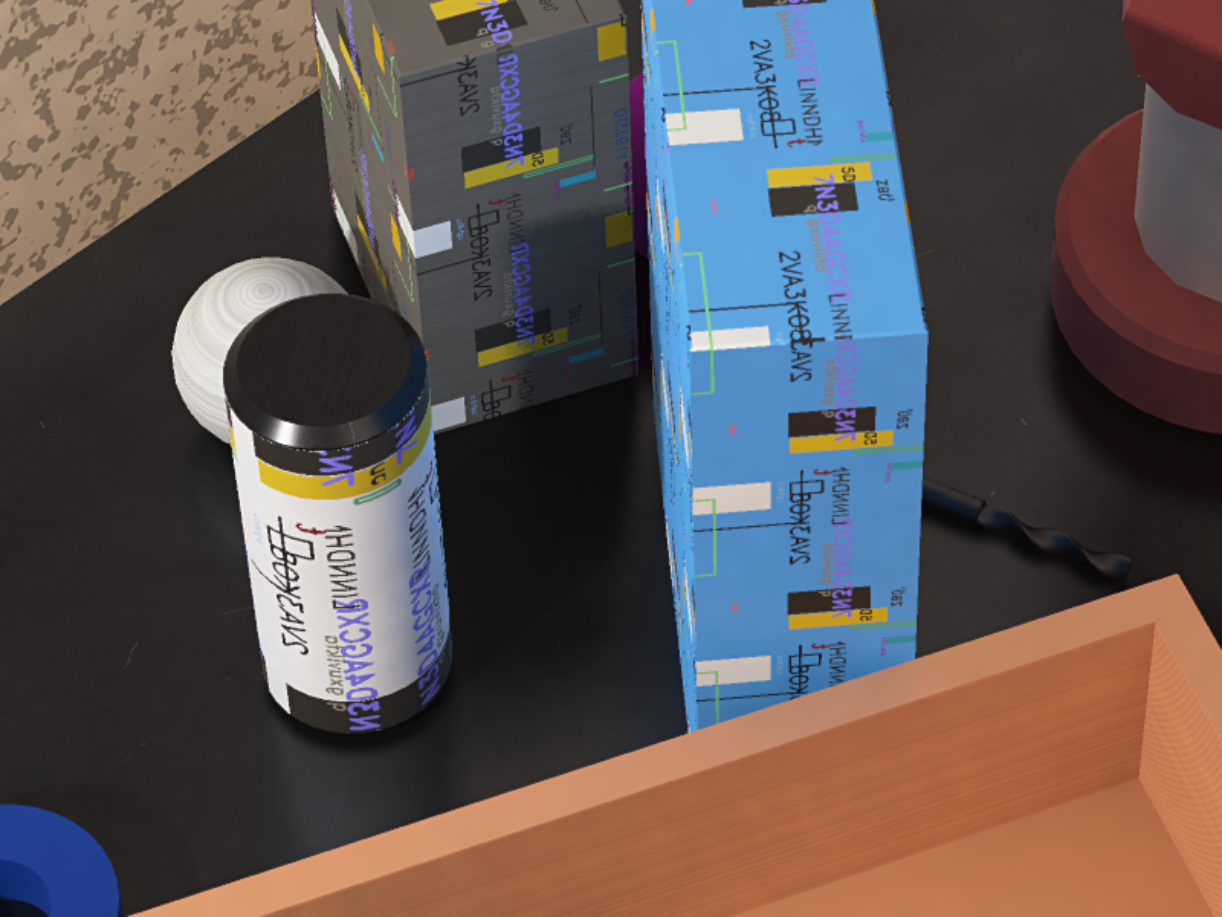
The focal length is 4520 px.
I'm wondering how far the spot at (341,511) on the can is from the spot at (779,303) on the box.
About 15.5 cm, straight-line.

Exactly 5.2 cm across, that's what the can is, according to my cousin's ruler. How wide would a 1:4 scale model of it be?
That would be 1.3 cm.

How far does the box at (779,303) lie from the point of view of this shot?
Depth: 109.6 cm.

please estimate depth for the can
Depth: 118.2 cm.

